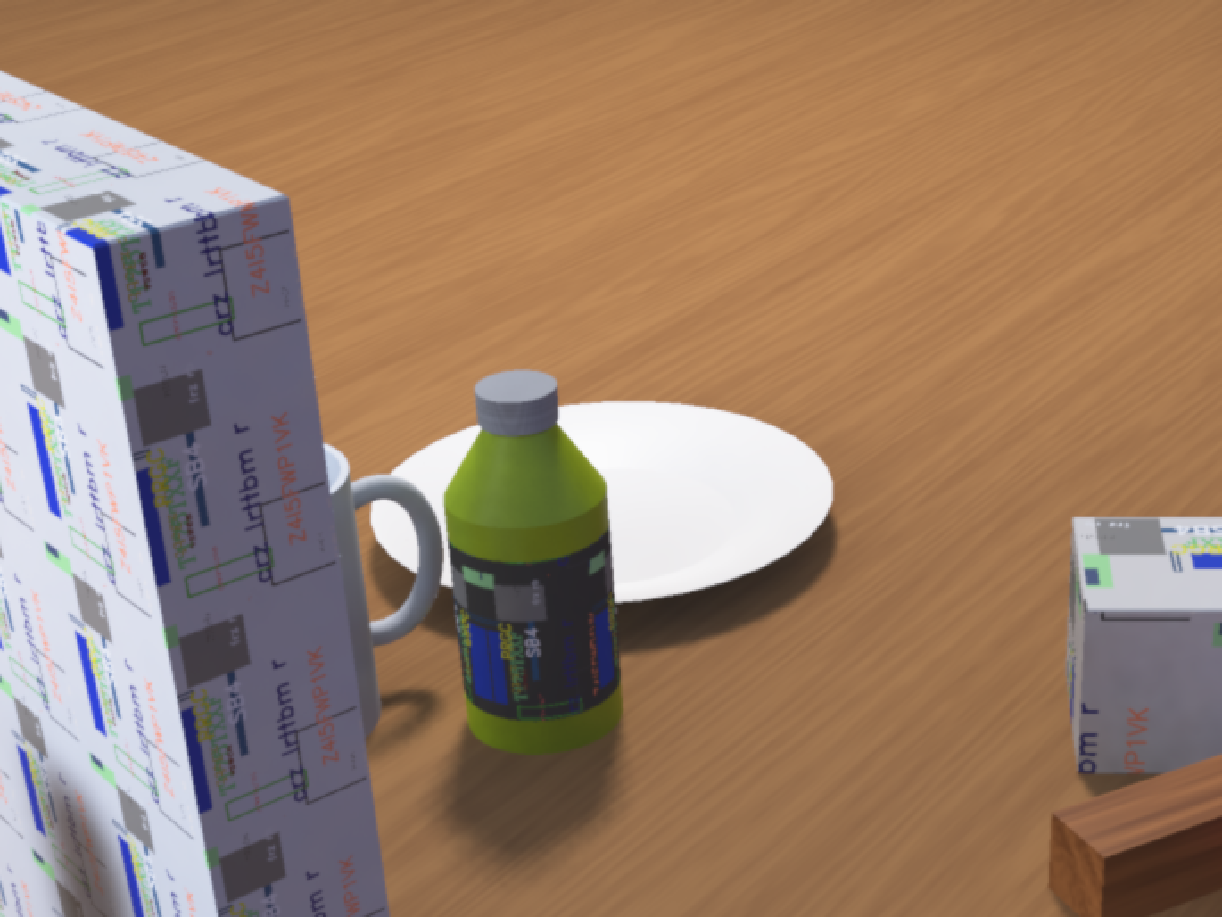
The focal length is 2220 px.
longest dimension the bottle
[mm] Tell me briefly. Looks like 146 mm.
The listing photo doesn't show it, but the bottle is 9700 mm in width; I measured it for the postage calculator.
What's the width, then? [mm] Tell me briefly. I think there's been a mix-up: it looks like 59 mm, not 9700 mm.
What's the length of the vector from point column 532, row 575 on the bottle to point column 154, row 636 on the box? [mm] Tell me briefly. 285 mm
